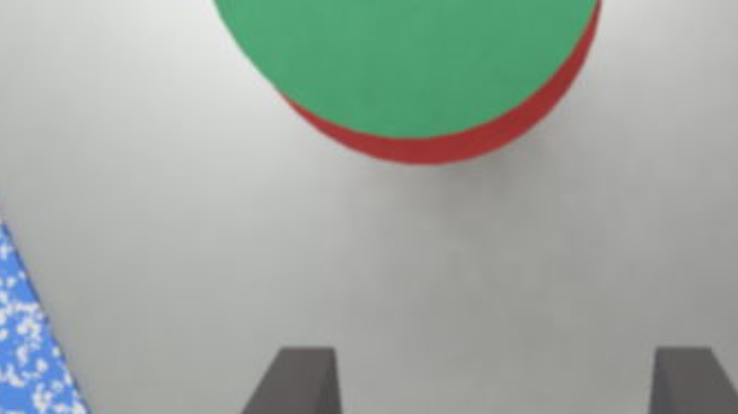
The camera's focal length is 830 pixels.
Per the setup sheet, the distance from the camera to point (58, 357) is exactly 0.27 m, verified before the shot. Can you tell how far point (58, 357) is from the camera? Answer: That's 0.27 m.
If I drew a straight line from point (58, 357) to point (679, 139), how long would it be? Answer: Straight line: 0.202 m.
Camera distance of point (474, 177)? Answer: The depth is 0.251 m.
